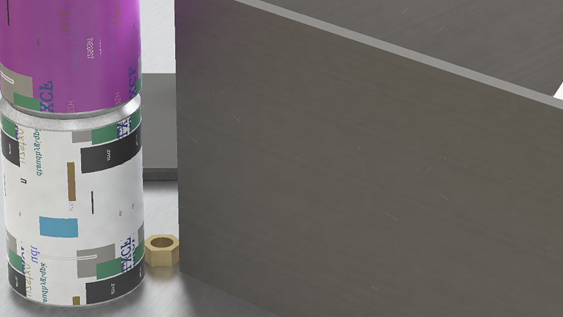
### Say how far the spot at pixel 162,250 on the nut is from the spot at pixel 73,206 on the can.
0.085 m

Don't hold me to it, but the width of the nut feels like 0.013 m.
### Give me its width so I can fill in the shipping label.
0.018 m

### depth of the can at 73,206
1.135 m

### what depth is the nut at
1.205 m

